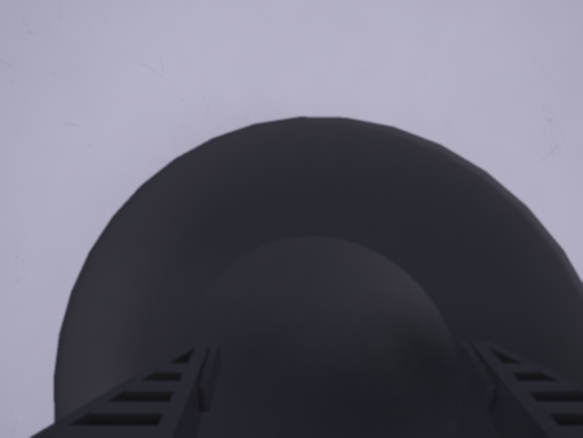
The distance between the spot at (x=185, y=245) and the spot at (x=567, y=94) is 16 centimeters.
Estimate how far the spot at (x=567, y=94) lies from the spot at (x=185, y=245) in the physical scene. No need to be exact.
16 centimeters.

